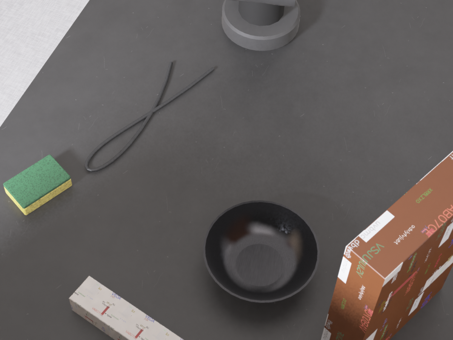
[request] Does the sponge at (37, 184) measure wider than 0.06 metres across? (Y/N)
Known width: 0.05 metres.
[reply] N
